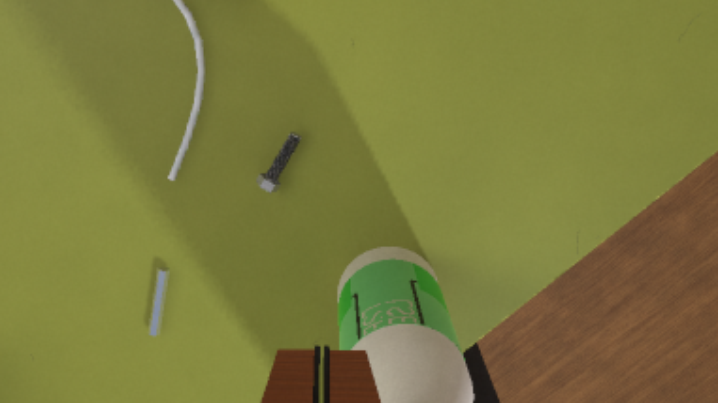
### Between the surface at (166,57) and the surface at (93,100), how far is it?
1.5 inches

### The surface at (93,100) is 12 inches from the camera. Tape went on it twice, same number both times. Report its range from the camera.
12 inches

